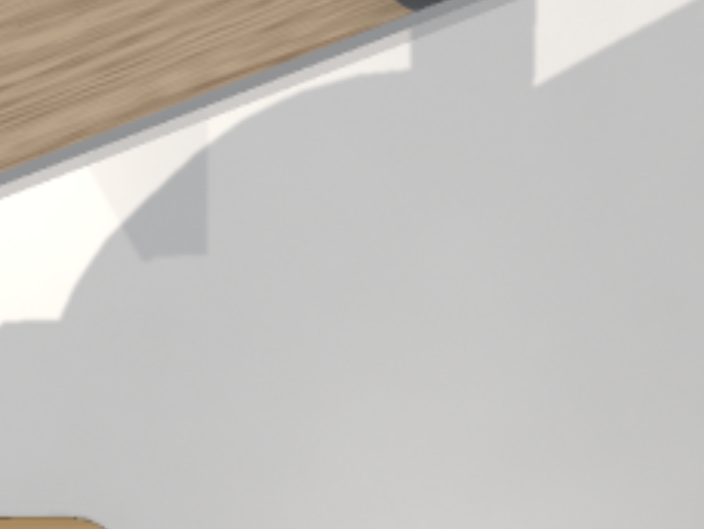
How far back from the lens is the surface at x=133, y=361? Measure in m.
0.234 meters

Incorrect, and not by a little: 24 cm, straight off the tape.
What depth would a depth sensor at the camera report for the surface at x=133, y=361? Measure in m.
0.24 meters

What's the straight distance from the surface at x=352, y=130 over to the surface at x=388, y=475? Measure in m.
0.067 meters

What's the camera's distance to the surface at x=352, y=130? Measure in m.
0.238 meters

